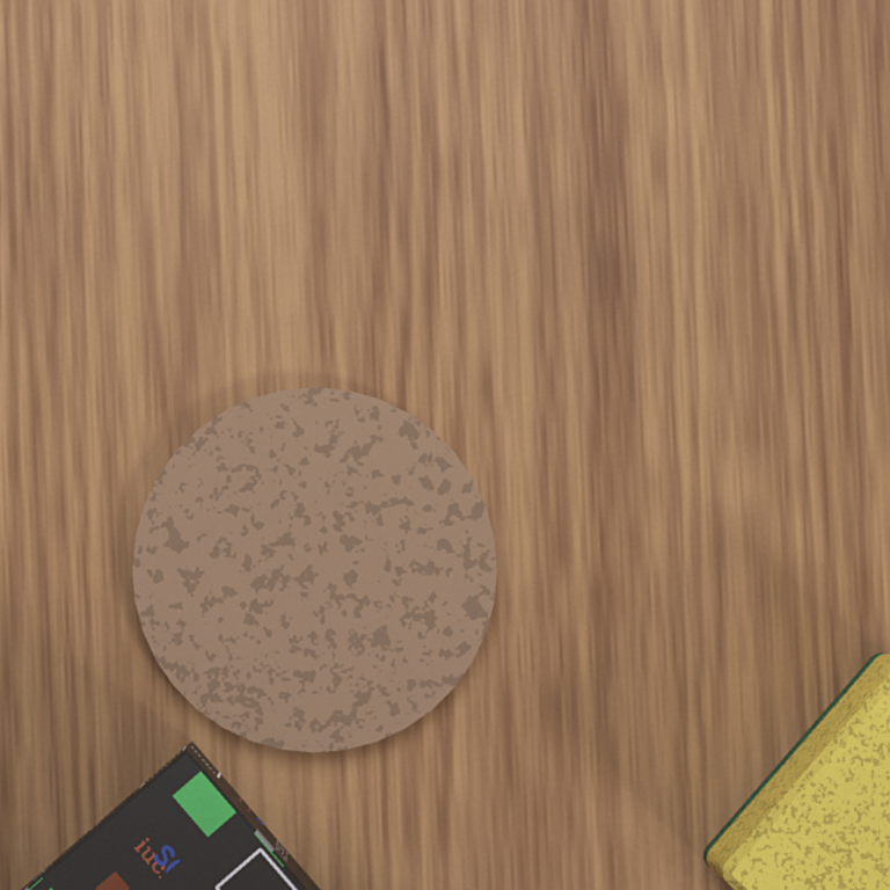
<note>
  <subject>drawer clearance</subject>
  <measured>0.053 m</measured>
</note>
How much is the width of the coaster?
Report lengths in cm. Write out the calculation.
Depth ≈ 72.2 cm
Edges: (186, 698), (442, 442)
Apparent span = sqrt((442 - 186)^2 + (698 - 442)^2) = 362 px
Focal length ≈ 2930 px
Physical span = depth * apparent span / focal length = 72.2 * 362 / 2930 = 8.9 cm
